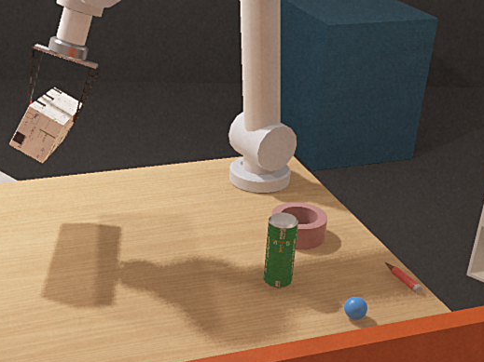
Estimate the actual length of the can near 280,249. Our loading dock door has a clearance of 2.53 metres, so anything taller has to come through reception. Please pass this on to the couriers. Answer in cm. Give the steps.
Distance ≈ 134.9 cm
Edges: (277, 287), (284, 213)
Size in pixels = √((284 - 277)² + (287 - 213)²) = 74 px
Focal length ≈ 750 px
Actual size = distance · size in pixels / focal length = 134.9 · 74 / 750 = 13.3 cm
